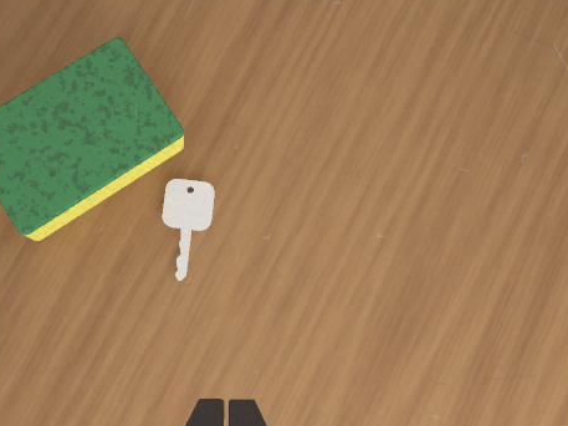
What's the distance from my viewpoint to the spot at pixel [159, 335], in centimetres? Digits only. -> 38.9
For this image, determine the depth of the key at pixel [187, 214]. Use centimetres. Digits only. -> 39.7
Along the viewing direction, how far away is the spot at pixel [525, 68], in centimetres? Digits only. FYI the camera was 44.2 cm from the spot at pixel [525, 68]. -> 44.2
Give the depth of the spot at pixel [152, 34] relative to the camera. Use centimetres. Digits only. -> 41
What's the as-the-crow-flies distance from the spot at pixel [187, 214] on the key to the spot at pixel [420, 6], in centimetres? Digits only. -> 19.3
